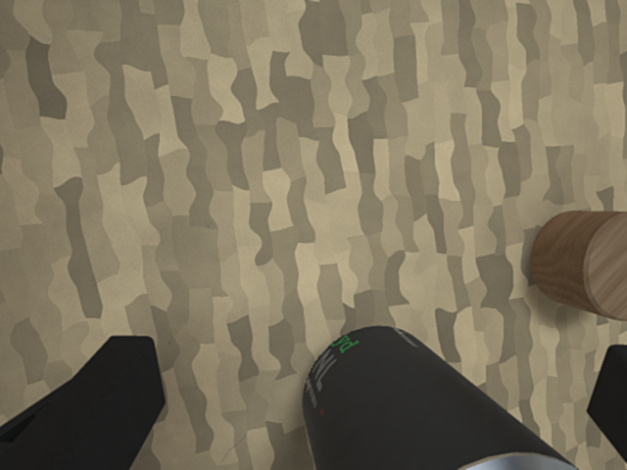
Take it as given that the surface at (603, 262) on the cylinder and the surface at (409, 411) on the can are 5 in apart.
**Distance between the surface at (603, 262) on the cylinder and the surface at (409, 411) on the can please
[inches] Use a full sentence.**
The direct distance between the surface at (603, 262) on the cylinder and the surface at (409, 411) on the can works out to 5 in.

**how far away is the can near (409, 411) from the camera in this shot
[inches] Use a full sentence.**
The camera is separated from the can near (409, 411) by 4.4 in.

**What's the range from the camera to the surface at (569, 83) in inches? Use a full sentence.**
The camera is separated from the surface at (569, 83) by 7.8 in.

